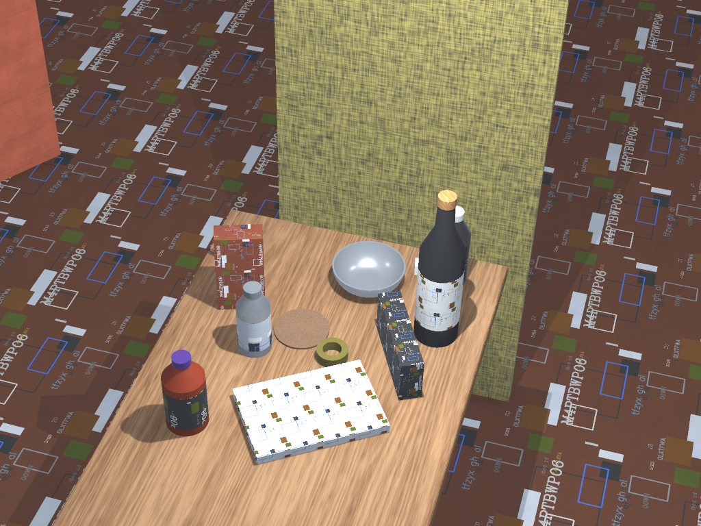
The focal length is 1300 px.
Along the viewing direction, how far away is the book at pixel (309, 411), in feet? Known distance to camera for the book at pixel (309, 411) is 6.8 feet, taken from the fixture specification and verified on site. 6.8 feet
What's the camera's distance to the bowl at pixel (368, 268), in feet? 7.7 feet
